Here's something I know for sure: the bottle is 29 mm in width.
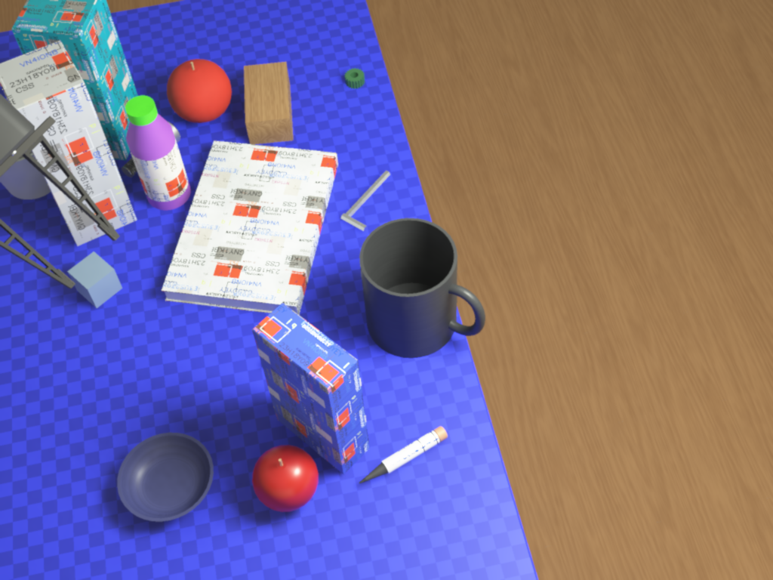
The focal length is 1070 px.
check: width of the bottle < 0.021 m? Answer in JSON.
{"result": false}
